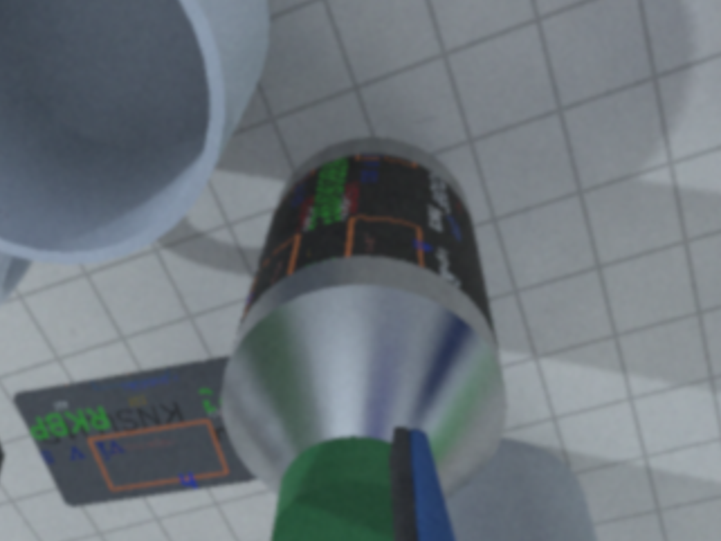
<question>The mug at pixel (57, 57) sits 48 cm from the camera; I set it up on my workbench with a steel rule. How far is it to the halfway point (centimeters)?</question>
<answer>24 centimetres</answer>
